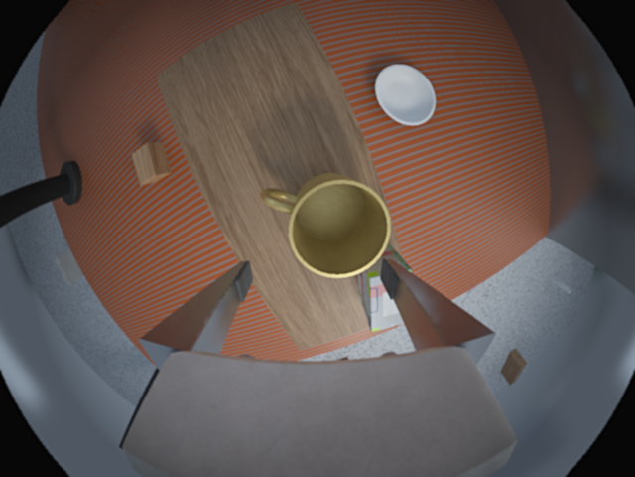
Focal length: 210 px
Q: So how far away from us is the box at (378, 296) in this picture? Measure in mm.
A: Roughly 233 mm.
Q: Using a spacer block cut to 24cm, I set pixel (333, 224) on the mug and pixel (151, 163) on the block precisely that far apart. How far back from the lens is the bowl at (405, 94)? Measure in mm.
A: It's 205 mm away.
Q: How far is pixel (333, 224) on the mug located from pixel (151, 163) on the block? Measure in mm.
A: You said it's 240 mm.
